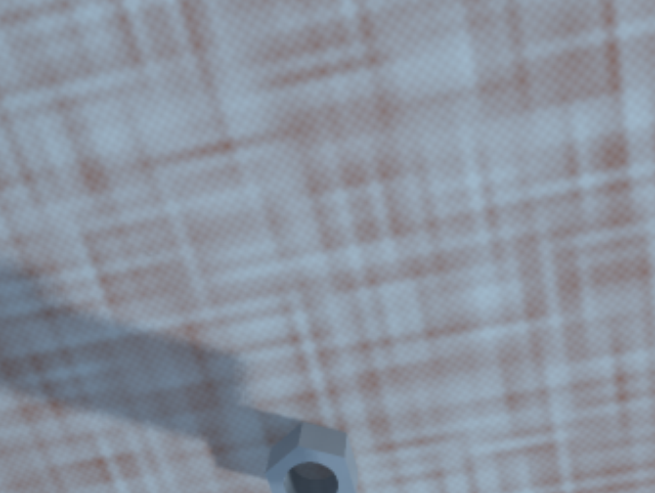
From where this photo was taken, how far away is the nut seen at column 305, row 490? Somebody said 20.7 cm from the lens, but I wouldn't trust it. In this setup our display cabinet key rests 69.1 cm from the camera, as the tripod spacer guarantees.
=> It's about 17 cm away.
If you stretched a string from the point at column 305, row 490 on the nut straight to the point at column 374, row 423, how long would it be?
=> Straight line: 2.4 cm.
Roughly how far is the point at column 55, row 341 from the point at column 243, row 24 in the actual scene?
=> ~8.5 cm
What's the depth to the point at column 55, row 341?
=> It's 16.7 cm away.
